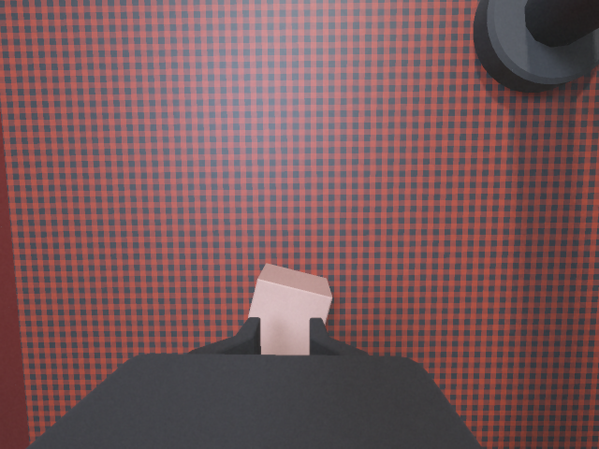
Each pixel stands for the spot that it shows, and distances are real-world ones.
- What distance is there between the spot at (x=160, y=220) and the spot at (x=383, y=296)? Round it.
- ~18 cm
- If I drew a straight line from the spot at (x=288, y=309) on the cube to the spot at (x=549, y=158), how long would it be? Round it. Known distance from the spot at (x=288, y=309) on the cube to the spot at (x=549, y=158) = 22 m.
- I think there's been a mix-up: it looks like 22 cm, not 22 m.
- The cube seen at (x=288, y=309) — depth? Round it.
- ~19 cm
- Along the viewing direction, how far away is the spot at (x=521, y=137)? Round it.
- ~23 cm
